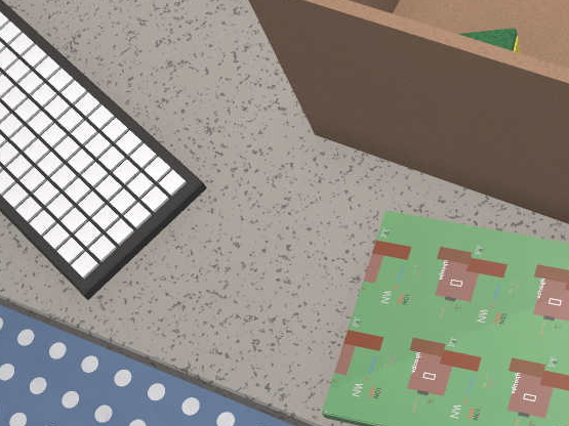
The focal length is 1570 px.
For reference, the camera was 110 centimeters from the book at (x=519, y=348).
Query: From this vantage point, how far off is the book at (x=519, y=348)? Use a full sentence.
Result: The z-distance from the camera to the book at (x=519, y=348) is 110 centimeters.
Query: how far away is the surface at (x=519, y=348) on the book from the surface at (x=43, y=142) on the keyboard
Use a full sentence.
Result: The vector from the surface at (x=43, y=142) on the keyboard to the surface at (x=519, y=348) on the book has a length of 43.1 centimeters.
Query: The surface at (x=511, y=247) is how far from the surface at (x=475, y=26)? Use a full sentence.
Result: A string stretched from the surface at (x=475, y=26) to the surface at (x=511, y=247) would measure 20.1 centimeters.
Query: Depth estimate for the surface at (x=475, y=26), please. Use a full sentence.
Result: The surface at (x=475, y=26) sits 123.8 centimeters from the camera.
